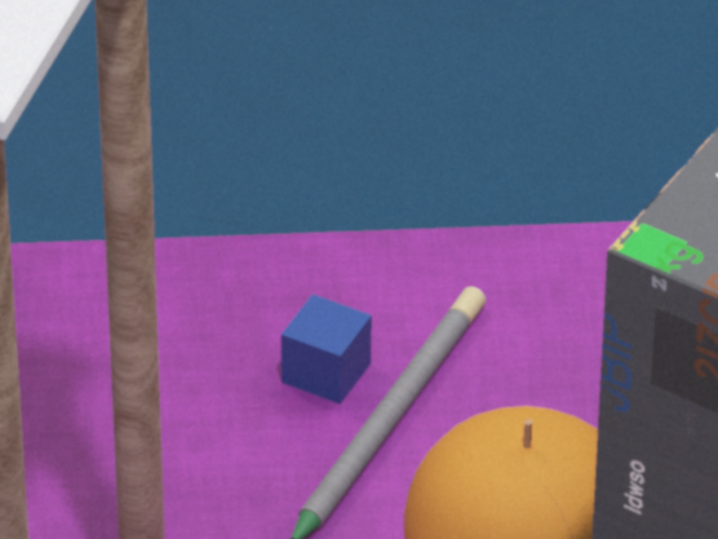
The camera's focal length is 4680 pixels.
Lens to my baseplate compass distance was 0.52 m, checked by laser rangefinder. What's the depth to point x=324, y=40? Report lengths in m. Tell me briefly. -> 2.68 m, roughly.
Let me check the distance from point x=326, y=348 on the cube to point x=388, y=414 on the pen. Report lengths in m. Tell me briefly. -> roughly 0.03 m
